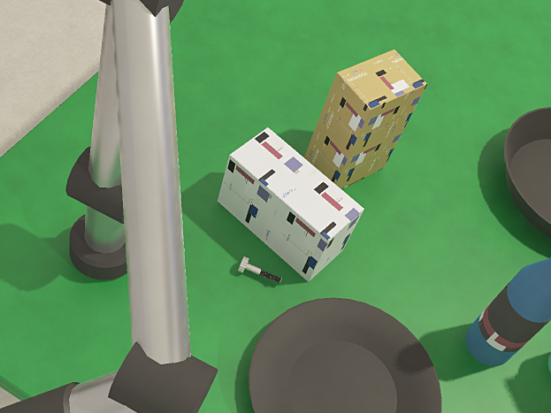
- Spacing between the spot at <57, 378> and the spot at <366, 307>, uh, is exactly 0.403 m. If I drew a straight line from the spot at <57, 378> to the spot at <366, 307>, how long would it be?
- 0.403 m.
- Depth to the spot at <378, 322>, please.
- 1.082 m.
